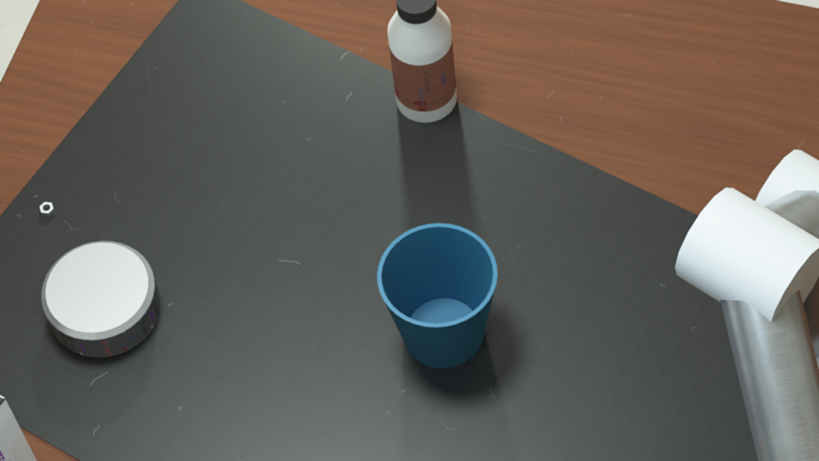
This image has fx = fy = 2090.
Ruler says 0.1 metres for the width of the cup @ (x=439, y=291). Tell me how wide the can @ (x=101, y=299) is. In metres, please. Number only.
0.1
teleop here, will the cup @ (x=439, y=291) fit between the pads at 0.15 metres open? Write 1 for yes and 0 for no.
1
